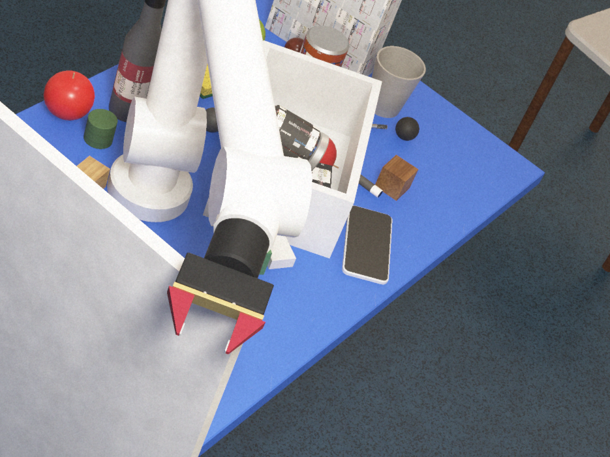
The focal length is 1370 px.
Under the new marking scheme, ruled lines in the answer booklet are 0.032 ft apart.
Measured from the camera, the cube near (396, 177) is 7.1 ft away.
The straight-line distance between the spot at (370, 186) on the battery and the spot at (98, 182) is 1.5 ft.
